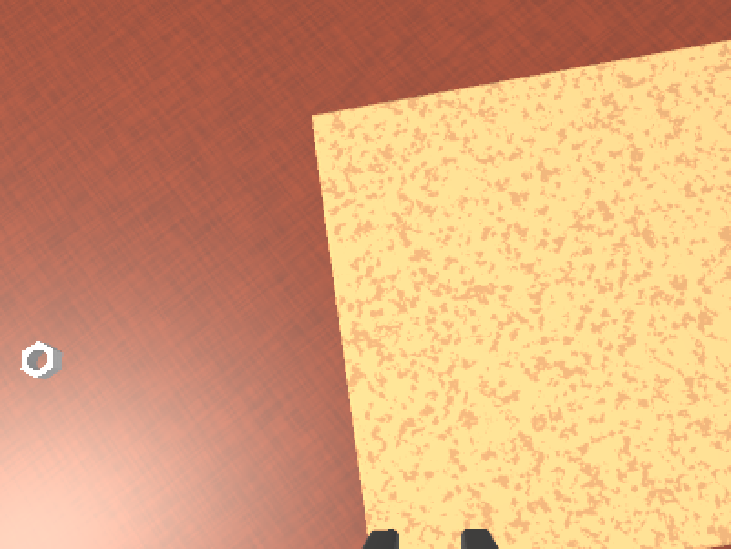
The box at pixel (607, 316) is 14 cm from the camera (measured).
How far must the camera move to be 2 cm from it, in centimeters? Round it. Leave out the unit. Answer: 12
